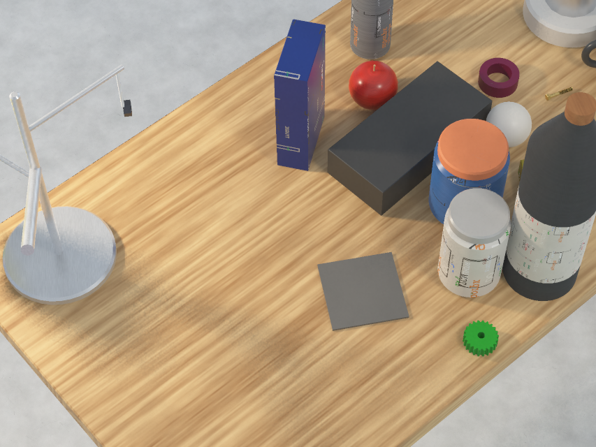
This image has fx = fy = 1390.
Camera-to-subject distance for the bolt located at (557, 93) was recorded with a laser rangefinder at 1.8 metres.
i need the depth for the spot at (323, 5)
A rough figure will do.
2.9 metres
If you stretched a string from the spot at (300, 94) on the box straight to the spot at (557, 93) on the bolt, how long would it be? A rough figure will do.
0.4 metres
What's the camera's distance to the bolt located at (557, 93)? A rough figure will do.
1.8 metres
